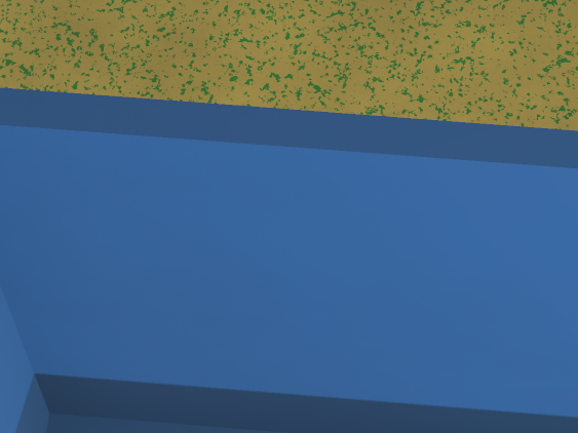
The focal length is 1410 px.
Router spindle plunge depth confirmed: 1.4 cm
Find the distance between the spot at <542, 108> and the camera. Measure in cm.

63.8 cm

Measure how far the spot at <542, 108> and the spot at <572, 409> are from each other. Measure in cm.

17.2 cm

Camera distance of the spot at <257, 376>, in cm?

51 cm

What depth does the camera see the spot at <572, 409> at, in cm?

51.4 cm

